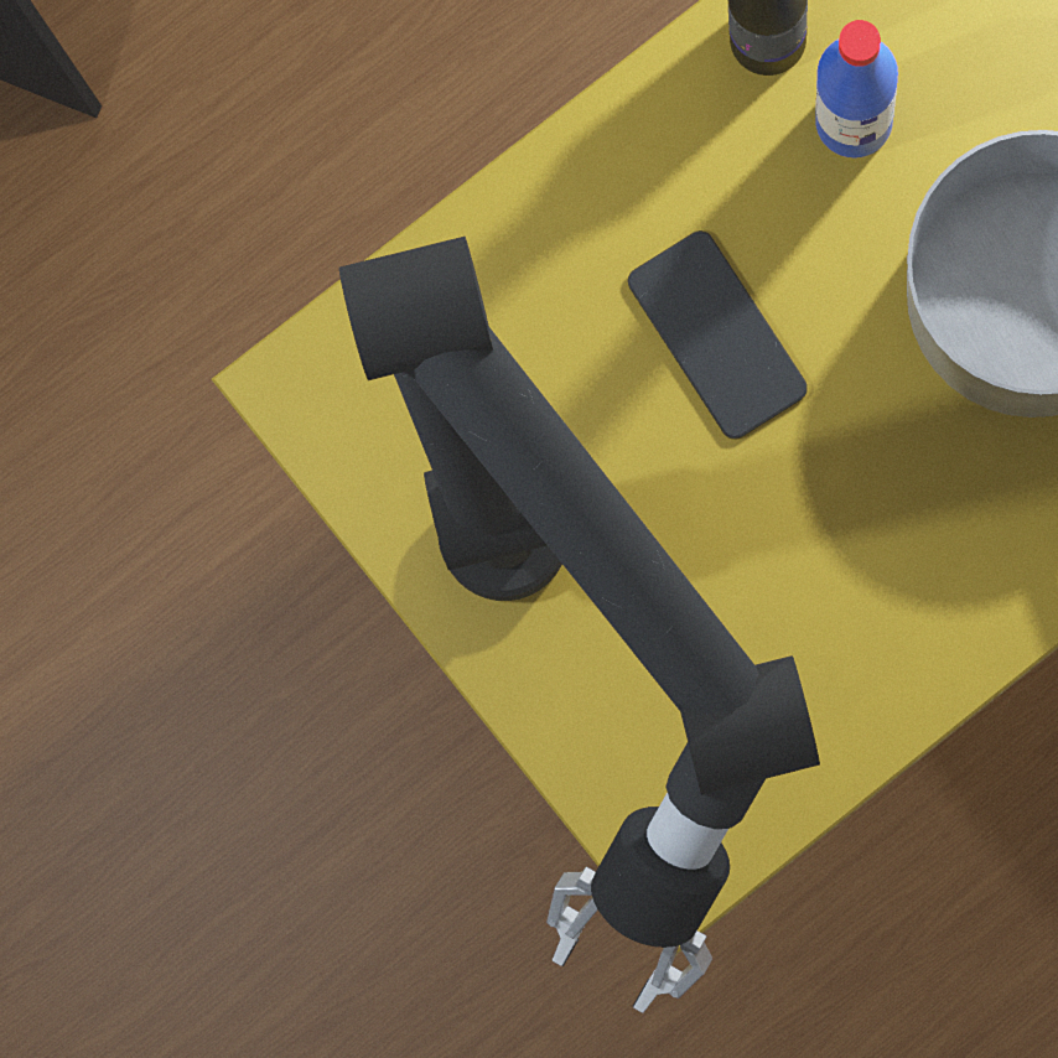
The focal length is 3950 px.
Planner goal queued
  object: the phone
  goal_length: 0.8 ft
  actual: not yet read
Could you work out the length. Probably 0.5 ft.
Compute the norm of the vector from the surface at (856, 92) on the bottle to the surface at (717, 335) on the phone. Somewhere around 0.8 ft.
